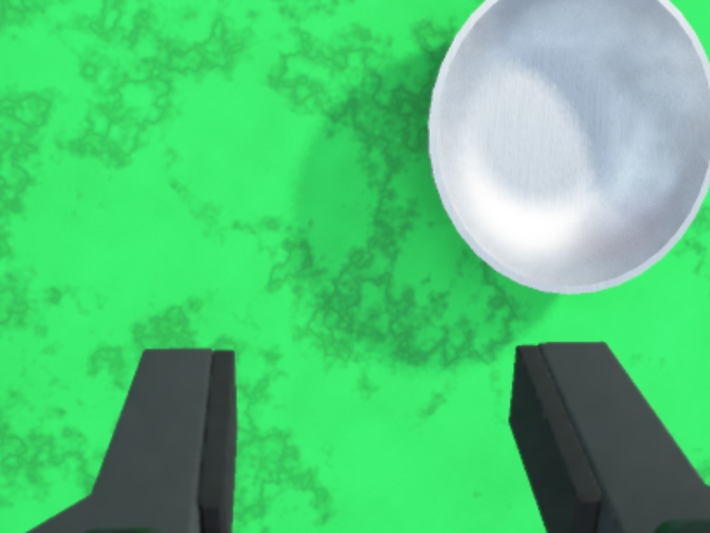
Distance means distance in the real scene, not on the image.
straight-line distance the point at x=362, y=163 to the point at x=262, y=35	62 mm
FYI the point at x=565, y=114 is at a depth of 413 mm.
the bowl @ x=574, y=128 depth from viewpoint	415 mm
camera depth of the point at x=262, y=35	370 mm
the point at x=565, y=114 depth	413 mm
